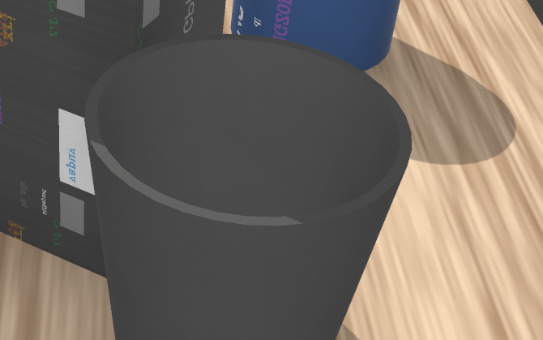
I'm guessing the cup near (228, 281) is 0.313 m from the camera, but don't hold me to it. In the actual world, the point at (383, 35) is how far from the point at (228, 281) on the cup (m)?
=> 0.253 m
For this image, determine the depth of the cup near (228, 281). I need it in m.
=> 0.243 m
